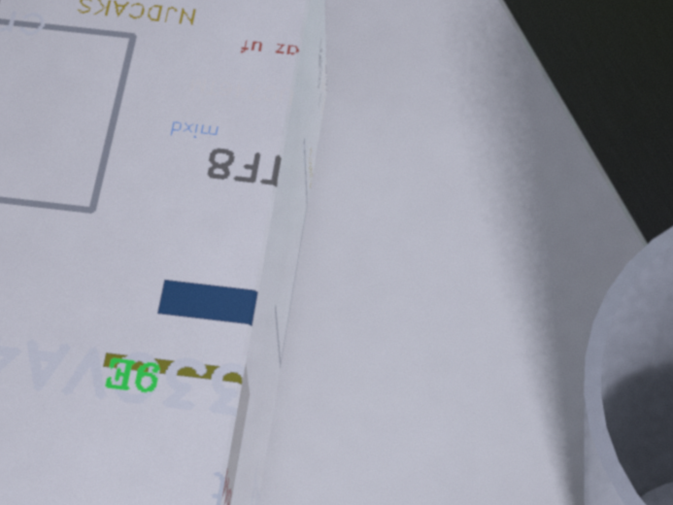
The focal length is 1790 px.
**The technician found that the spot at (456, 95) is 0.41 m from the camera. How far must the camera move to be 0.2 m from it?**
0.21 m.

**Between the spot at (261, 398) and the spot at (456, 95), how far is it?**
About 0.1 m.

